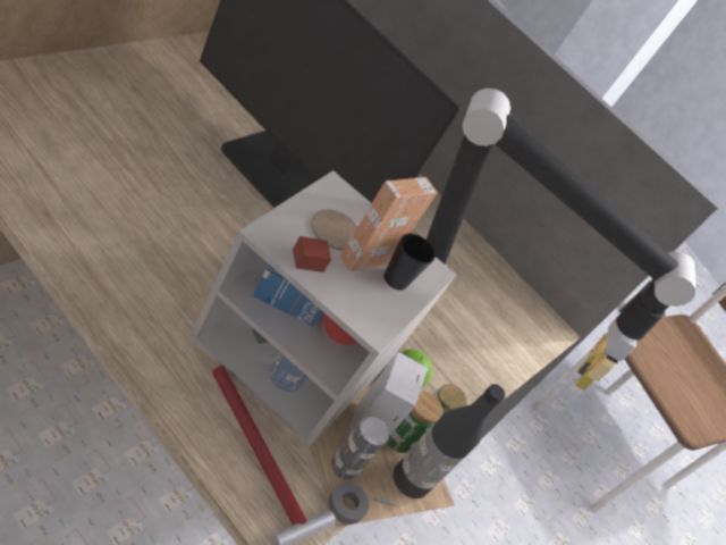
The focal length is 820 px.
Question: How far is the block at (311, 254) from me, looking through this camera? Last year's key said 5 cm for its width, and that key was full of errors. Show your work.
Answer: Real size ≈ 6.1 cm
Edges: (292, 251), (330, 257)
Apparent size = √((330 − 292)² + (257 − 251)²) = 38 px
Distance from the camera = focal length × real size ÷ apparent size = 820 × 6.1 ÷ 38 = 131.6 cm
